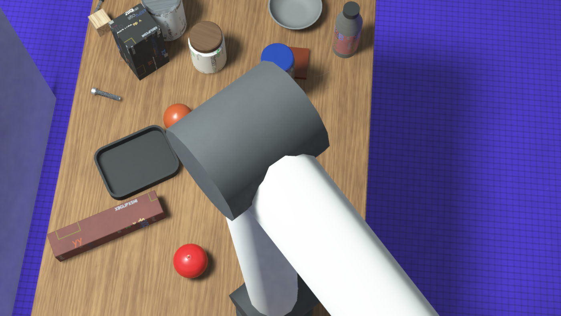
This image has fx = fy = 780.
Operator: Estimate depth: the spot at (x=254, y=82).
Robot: Approximately 0.681m.
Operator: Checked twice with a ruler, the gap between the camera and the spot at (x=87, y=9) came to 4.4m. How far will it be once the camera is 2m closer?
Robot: Going by the figure you gave, it's 2.4m.
